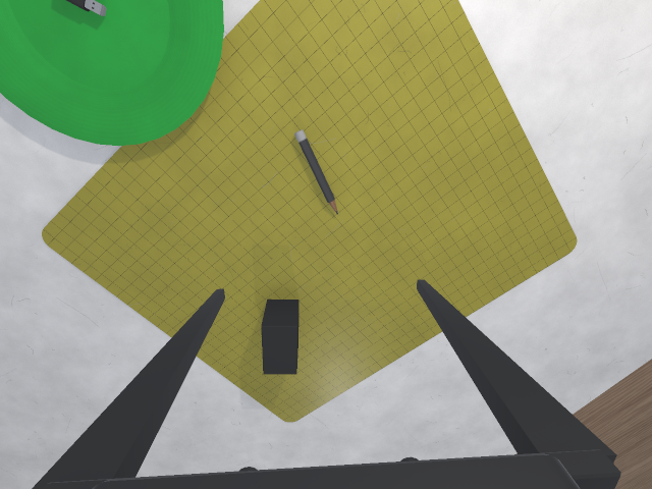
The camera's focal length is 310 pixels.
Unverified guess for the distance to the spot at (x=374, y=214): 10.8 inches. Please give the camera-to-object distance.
13.6 inches
